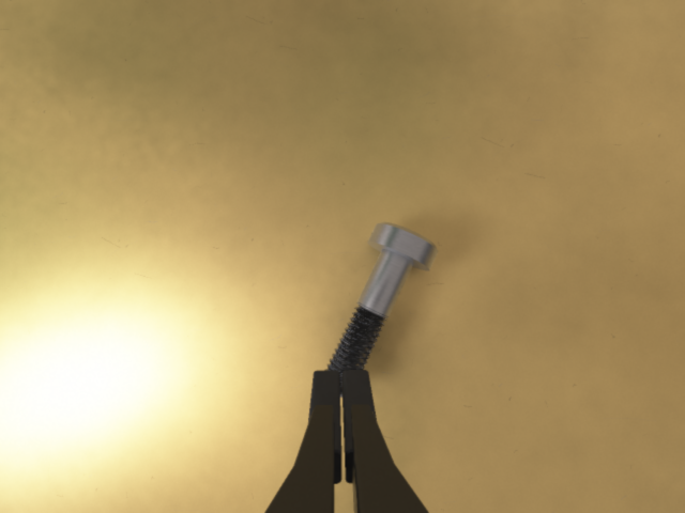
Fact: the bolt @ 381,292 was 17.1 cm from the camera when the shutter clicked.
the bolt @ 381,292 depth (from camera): 17.1 cm
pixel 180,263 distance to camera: 21.2 cm
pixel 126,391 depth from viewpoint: 20.6 cm
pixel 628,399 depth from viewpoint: 18.2 cm
